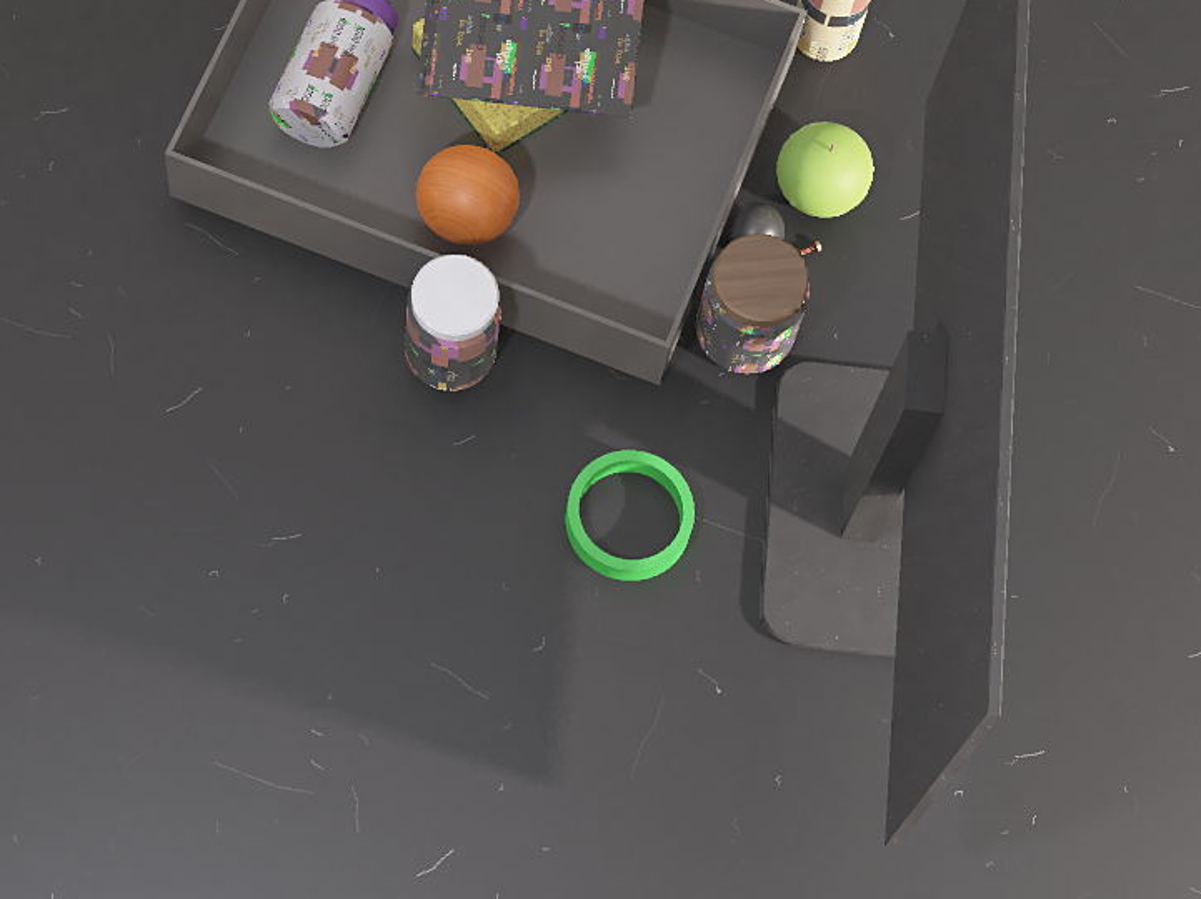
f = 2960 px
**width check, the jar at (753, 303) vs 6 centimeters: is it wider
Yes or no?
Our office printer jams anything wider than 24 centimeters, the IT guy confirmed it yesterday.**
Yes

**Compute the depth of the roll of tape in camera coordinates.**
Roughly 217 centimeters

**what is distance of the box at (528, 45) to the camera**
Roughly 221 centimeters

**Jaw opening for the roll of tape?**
Roughly 9 centimeters

